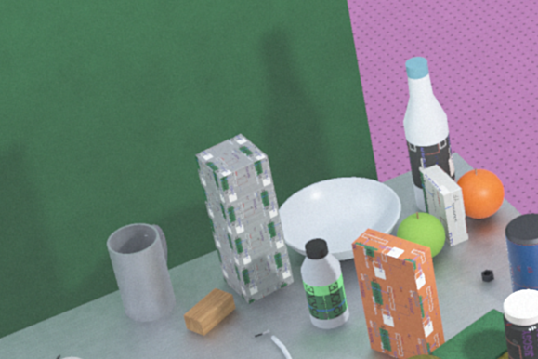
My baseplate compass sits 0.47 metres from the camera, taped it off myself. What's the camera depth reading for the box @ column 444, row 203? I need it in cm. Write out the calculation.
Actual size ≈ 11.2 cm
Edges: (438, 165), (450, 246)
Size in pixels = sqrt((450 - 438)^2 + (246 - 165)^2) = 82 px
Focal length ≈ 2120 px
Depth = focal length * actual size / size in pixels = 2120 * 11.2 / 82 = 289.6 cm
